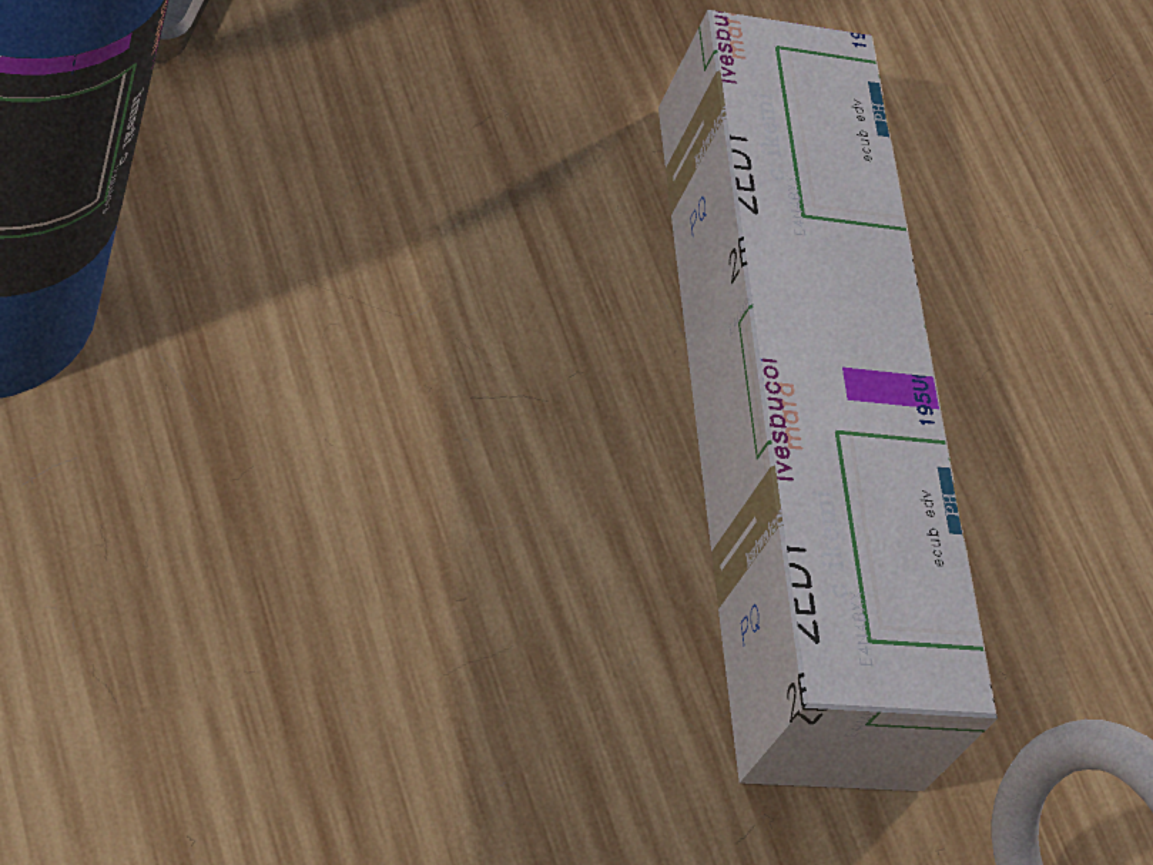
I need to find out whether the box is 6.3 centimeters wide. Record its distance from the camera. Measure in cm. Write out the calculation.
Physical size ~ 5.8 cm
Edges: (696, 414), (935, 386)
Apparent size = sqrt((935 - 696)**2 + (414 - 386)**2) = 241 px
Focal length ~ 2360 px
Distance from the camera = focal length * physical size / apparent size = 2360 * 5.8 / 241 = 56.8 cm
